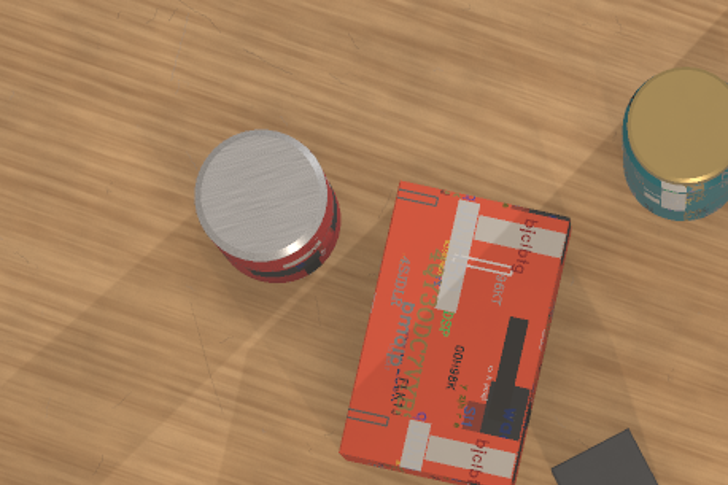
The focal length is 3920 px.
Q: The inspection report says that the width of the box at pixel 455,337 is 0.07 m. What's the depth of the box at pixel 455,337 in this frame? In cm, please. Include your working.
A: True span ≈ 7.0 cm (as stated)
Endpoints: (370, 319), (542, 357)
Span in the image = √((542 - 370)² + (357 - 319)²) = 176 px
Distance = focal length · true span / span in the image = 3920 · 7.0 / 176 = 155.9 cm
